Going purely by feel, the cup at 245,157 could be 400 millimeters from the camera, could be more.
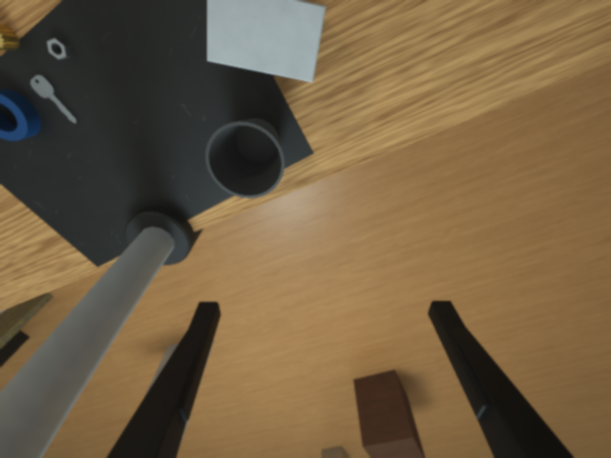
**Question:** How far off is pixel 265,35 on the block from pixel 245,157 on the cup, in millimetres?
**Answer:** ~146 millimetres.

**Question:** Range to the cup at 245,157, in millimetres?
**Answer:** ~356 millimetres.

